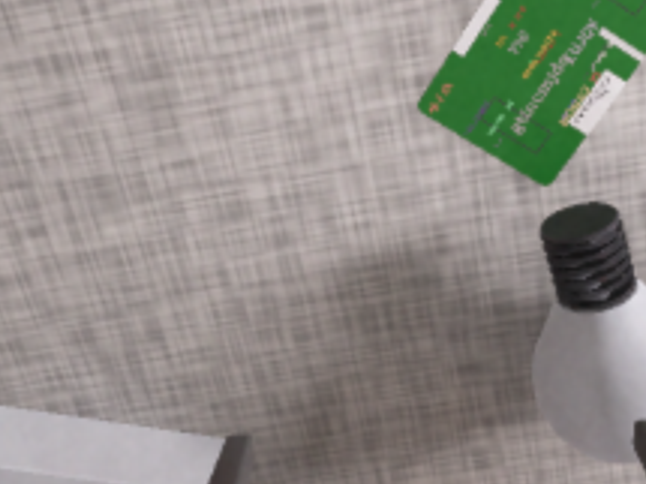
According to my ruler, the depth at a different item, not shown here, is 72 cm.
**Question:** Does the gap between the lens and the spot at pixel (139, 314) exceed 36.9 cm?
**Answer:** No

